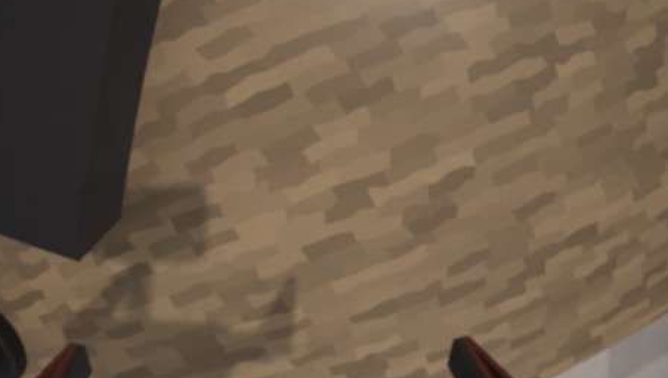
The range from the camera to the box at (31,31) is 155mm.
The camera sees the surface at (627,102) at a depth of 252mm.
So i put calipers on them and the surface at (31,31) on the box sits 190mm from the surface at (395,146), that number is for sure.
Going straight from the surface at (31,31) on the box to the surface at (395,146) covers 190mm.
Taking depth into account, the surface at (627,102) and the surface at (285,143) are 221mm apart.
